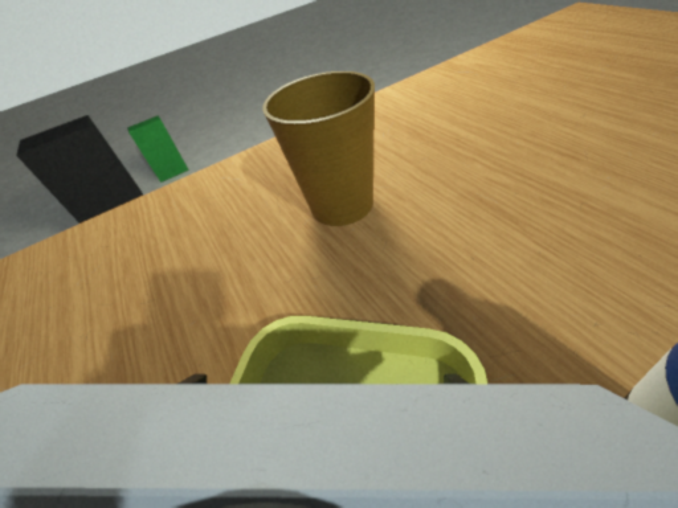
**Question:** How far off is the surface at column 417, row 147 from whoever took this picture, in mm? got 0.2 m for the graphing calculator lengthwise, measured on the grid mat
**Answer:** 415

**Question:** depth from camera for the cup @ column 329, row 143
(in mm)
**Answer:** 271

